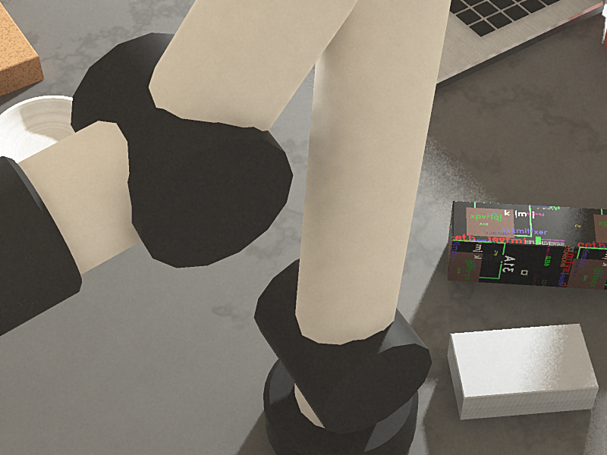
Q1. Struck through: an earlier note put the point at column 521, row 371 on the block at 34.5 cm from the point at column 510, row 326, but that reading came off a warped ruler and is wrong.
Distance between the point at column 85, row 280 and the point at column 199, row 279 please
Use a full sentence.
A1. Between the point at column 85, row 280 and the point at column 199, row 279, the distance is 8.4 cm.

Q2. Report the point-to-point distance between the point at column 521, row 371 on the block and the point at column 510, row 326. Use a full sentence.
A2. The segment joining the point at column 521, row 371 on the block and the point at column 510, row 326 has a length of 6.3 cm.

